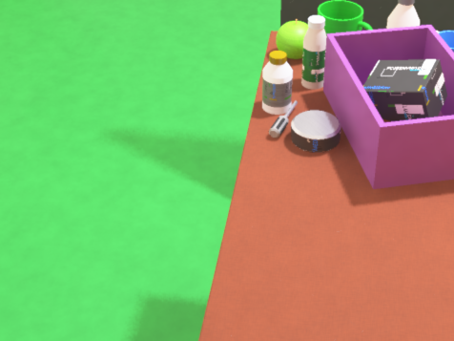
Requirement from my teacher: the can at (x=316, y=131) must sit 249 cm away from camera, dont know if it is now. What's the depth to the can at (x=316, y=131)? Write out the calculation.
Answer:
Real size ≈ 8.2 cm
Edge pixels: (291, 131), (340, 131)
Apparent size = 340 - 291 = 49 px
Focal length ≈ 820 px
Depth = focal length × real size / apparent size = 820 × 8.2 / 49 = 137.2 cm
